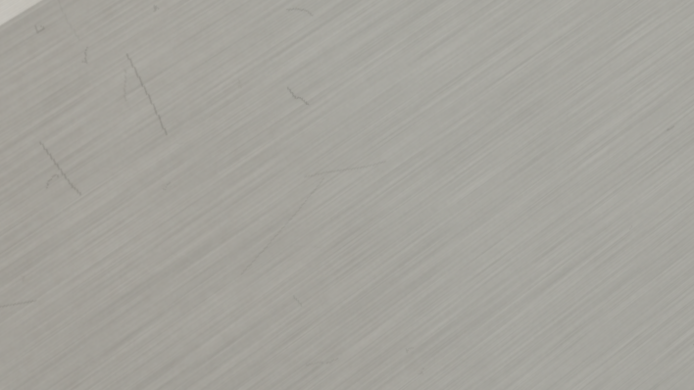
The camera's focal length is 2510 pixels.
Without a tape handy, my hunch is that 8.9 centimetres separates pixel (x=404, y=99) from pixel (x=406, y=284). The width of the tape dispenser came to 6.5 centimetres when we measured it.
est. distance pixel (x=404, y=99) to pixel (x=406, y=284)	7.6 centimetres
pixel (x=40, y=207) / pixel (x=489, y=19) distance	19.3 centimetres
